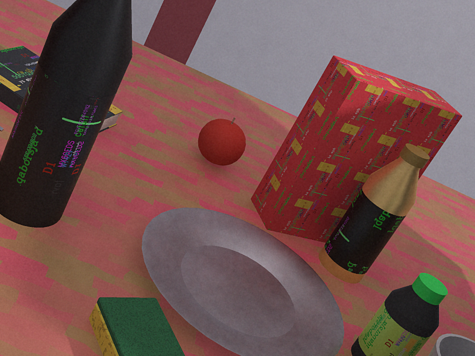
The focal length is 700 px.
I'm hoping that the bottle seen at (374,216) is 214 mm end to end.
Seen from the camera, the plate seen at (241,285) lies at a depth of 724 mm.
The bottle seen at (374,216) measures 56 mm across.
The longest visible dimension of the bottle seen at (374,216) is 180 mm.
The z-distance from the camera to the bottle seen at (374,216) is 793 mm.
